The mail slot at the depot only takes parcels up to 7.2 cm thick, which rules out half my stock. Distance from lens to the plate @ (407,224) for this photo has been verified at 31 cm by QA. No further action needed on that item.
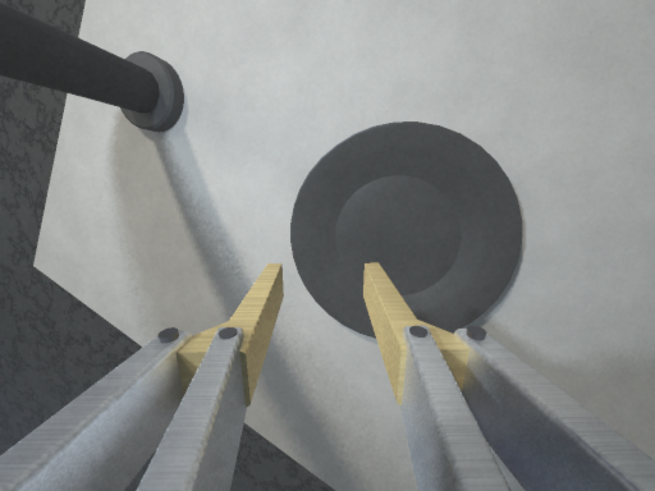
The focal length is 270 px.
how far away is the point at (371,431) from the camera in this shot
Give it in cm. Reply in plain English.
The camera sees the point at (371,431) at a depth of 38.6cm.
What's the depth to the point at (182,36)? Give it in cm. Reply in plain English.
The point at (182,36) has a depth from the camera of 33.2cm.
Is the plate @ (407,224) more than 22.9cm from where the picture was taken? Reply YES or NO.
YES
